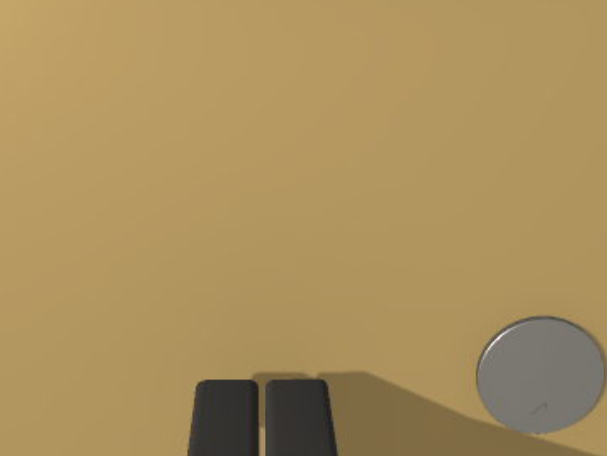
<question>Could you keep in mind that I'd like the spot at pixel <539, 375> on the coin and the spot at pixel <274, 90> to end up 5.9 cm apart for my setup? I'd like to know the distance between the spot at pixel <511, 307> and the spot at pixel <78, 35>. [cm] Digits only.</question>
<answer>9.2</answer>
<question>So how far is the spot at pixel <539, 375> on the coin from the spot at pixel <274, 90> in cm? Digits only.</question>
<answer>7.3</answer>
